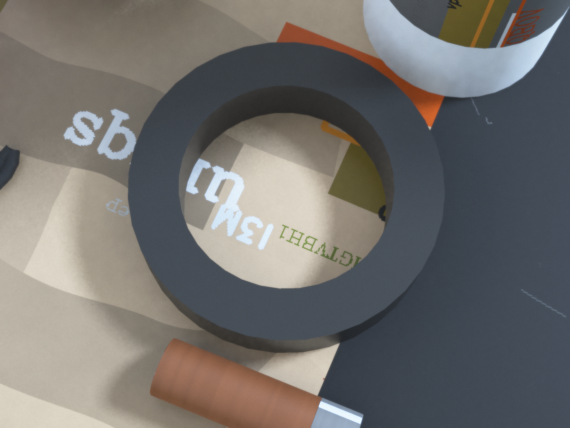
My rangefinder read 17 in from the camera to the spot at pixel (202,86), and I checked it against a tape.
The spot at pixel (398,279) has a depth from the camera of 15.9 in.
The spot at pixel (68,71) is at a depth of 18.4 in.
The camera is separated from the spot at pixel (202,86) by 17 in.
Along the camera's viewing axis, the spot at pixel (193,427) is 16.3 in out.
